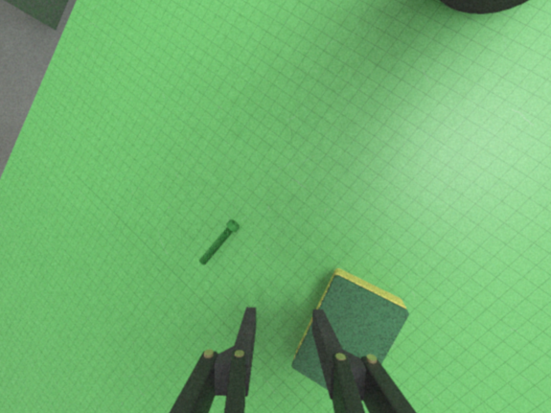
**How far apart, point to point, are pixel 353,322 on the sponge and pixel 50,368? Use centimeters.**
Approx. 40.7 cm

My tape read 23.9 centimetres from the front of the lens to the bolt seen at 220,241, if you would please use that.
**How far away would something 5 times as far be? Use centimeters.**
119.5 cm

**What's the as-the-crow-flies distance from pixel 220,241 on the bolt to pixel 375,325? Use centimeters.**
Approx. 14.8 cm

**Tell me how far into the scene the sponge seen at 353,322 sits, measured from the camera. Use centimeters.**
Approx. 19 cm

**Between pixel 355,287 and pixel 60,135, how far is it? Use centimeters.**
Approx. 37.8 cm

